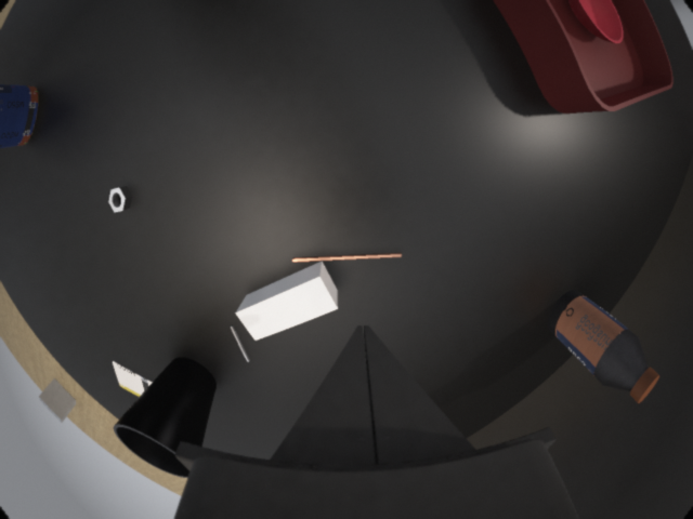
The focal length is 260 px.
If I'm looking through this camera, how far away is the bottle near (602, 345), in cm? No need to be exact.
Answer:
Roughly 15 centimeters.
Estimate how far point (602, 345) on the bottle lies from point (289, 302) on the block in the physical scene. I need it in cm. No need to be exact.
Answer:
Roughly 27 centimeters.
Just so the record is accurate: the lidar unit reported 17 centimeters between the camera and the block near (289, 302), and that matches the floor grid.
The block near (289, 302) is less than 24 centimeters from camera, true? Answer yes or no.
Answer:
Yes.
